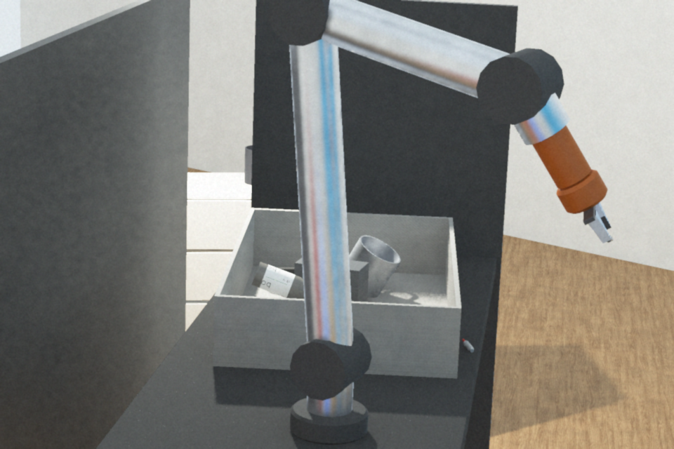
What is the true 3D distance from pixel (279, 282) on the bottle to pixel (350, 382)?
about 0.5 m

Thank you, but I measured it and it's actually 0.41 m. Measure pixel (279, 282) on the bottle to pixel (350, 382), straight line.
0.41 m

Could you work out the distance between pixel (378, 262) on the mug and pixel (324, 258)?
about 0.58 m

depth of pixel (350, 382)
about 1.91 m

